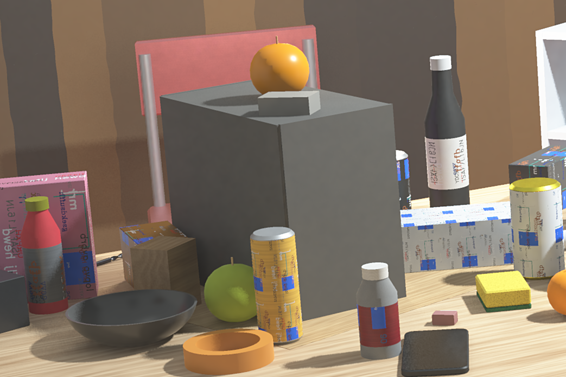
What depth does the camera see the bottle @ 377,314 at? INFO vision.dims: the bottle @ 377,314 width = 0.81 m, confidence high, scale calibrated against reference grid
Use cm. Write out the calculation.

0.81 m can't be right, so I'll go by the picture.
Actual span ≈ 4.6 cm
Opposite edges: (358, 312), (398, 309)
Apparent span = √((398 − 358)² + (312 − 309)²) = 40 px
Focal length ≈ 2090 px
Distance = focal length × actual span / apparent span = 2090 × 4.6 / 40 = 240.3 cm
